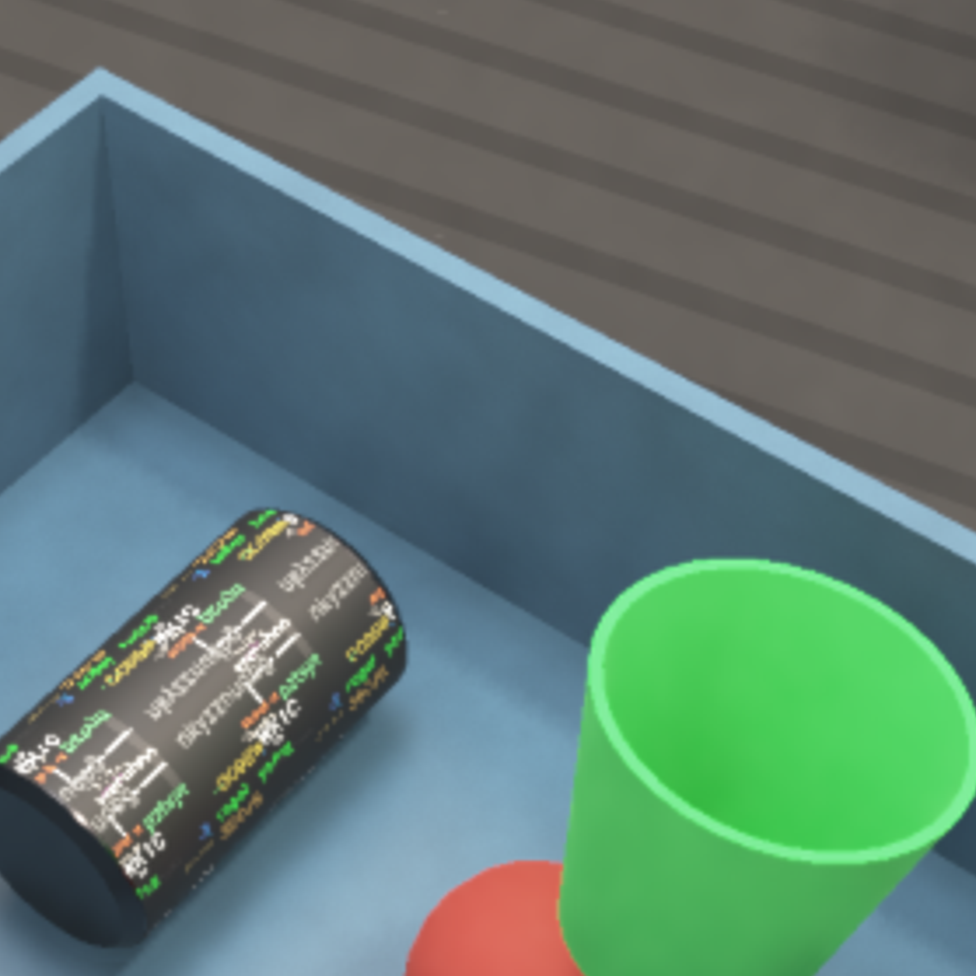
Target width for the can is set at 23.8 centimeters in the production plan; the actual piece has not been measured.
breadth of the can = 6.4 centimeters
